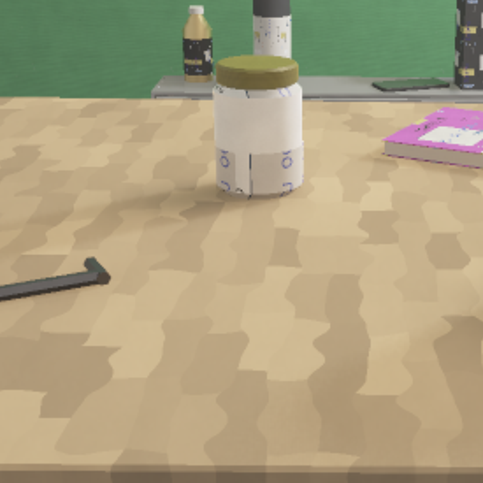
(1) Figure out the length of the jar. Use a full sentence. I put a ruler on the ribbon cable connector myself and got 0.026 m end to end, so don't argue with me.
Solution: The span of the jar along its longest direction is 0.104 m.
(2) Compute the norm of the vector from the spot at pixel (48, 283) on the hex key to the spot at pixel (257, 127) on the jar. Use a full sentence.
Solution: The distance from the spot at pixel (48, 283) on the hex key to the spot at pixel (257, 127) on the jar is 0.21 m.
